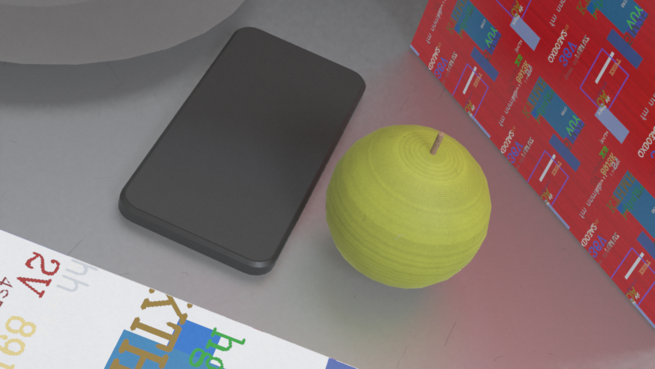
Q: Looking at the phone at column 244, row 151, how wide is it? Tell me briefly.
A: roughly 6.9 cm
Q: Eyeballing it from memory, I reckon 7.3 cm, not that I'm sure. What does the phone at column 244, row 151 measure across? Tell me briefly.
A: I'd estimate 6.9 cm.
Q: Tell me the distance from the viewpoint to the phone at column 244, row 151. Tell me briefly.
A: About 50.7 cm.
